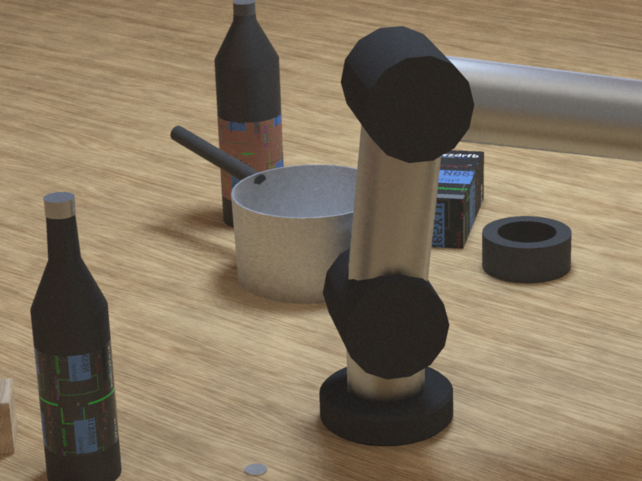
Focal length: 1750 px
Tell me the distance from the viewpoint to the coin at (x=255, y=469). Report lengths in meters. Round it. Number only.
1.8
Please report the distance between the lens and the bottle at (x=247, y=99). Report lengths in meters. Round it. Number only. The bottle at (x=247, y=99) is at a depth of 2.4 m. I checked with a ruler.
2.4
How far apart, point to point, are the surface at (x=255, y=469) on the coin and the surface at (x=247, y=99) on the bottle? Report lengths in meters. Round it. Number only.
0.7
